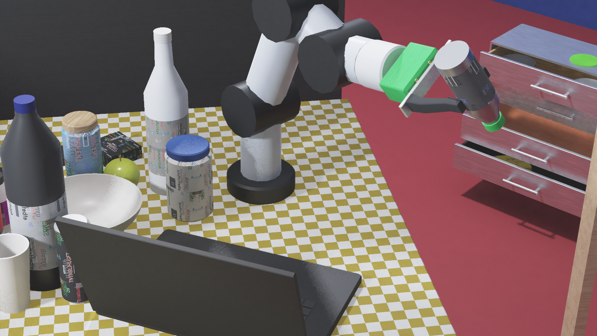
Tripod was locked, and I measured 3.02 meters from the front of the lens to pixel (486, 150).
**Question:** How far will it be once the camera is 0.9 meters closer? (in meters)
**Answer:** 2.12 meters

